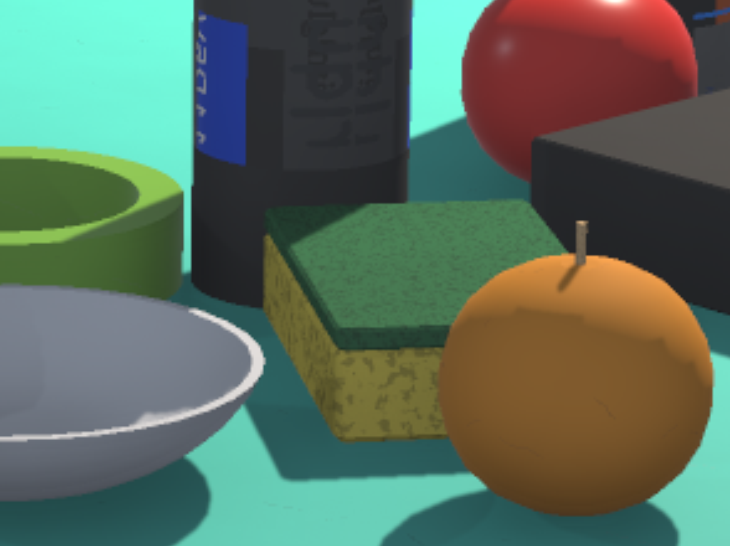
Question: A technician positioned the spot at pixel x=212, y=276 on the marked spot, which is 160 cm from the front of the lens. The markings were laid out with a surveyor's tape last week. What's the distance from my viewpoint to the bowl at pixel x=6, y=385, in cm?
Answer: 148.1

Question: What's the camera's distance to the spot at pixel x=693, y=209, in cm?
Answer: 159.6

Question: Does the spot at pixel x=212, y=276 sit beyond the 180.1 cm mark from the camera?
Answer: no

